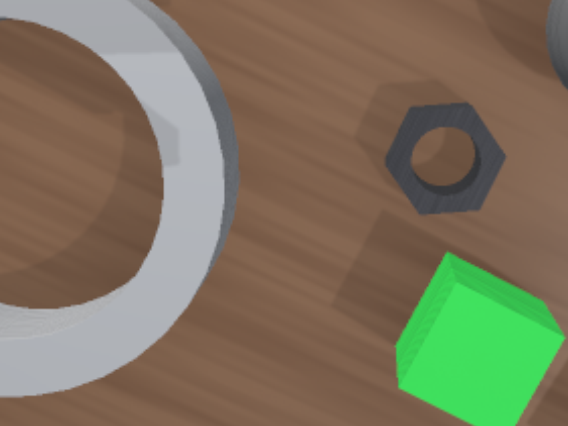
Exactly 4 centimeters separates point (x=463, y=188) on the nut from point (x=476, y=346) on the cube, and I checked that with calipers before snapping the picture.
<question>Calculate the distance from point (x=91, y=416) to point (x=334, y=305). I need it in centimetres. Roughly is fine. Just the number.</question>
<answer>7</answer>
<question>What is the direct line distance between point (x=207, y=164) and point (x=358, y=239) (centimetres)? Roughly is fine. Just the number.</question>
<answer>5</answer>
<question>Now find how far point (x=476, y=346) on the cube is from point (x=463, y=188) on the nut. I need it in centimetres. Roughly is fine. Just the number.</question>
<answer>4</answer>
